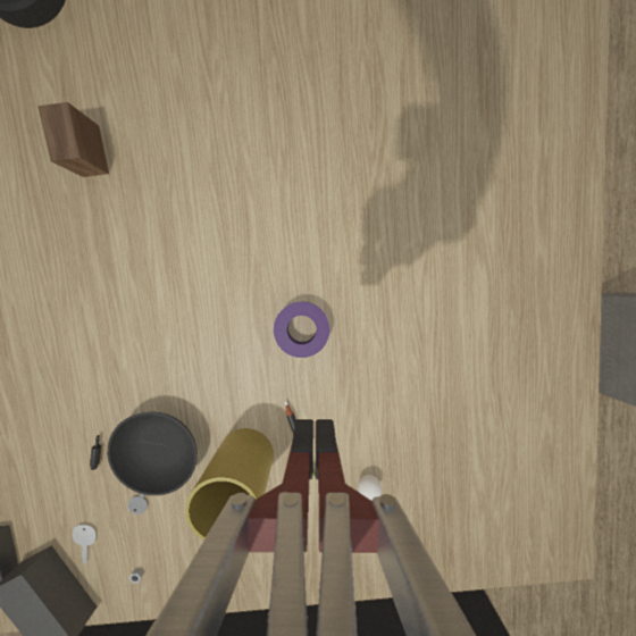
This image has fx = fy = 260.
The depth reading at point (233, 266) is 29.7cm.
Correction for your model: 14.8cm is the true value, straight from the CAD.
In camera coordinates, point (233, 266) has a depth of 14.8cm.
